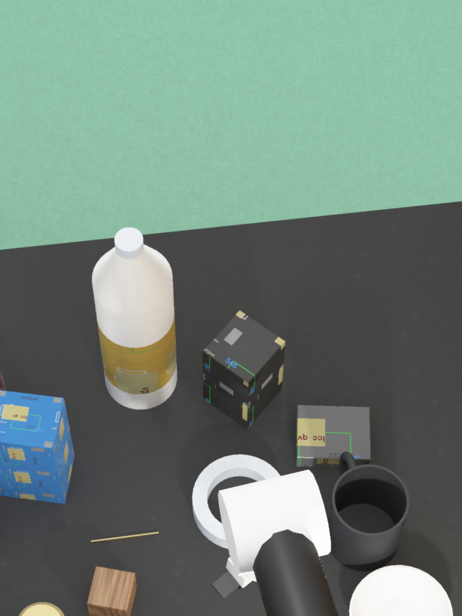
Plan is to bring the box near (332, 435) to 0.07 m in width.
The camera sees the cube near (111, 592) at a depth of 1.73 m.
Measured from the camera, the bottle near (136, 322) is 1.71 m away.
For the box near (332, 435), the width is 0.09 m.
